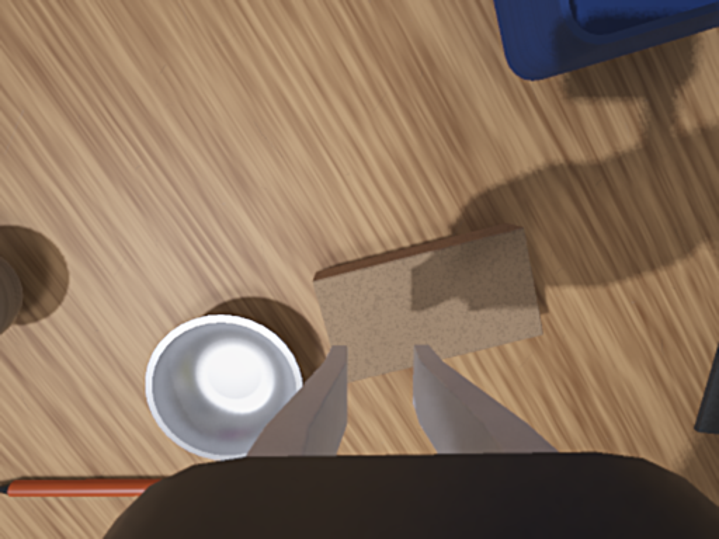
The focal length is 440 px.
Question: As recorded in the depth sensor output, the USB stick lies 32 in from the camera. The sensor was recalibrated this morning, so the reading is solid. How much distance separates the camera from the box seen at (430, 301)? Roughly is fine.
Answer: 9 in

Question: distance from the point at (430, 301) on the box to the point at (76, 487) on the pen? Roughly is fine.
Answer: 10 in

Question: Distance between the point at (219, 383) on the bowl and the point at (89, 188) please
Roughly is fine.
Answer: 5 in

